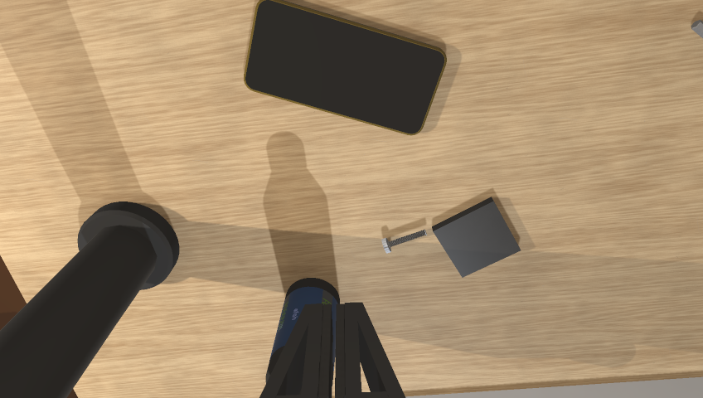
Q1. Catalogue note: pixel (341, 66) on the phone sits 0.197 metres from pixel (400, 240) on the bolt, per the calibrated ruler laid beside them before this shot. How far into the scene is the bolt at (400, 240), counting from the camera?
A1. 0.52 metres

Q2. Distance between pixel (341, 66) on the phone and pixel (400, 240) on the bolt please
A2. 0.197 metres

